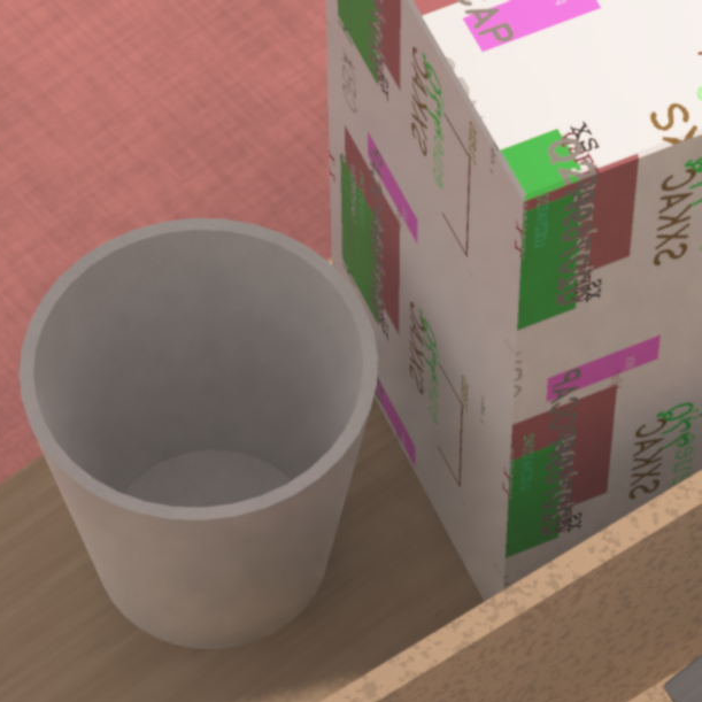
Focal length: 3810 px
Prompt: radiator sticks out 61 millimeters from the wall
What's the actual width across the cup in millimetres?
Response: I'd say 72 millimeters.

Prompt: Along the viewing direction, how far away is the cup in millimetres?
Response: 864 millimeters from the camera.

